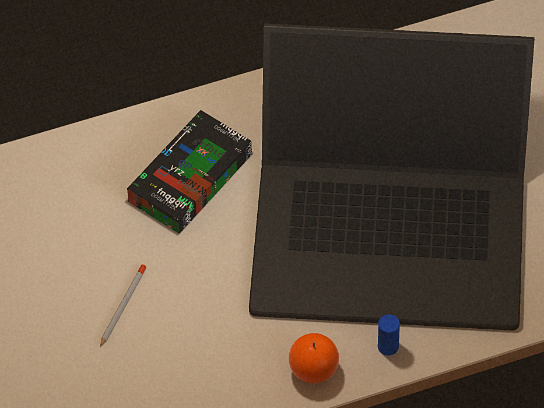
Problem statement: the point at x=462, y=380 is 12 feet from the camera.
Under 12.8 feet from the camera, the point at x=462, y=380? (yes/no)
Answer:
yes
